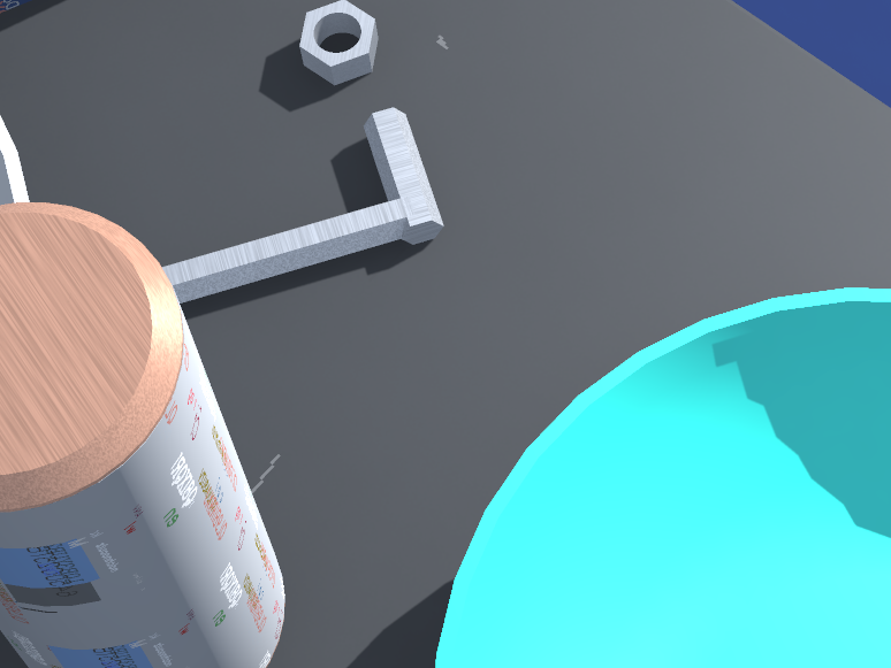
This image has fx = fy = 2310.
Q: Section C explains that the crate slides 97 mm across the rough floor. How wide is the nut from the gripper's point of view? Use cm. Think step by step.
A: Depth ~ 53.0 cm
Endpoints: (302, 55), (375, 29)
Apparent span = sqrt((375 - 302)**2 + (55 - 29)**2) = 77 px
Real span = depth * apparent span / focal length = 53.0 * 77 / 2310 = 1.8 cm
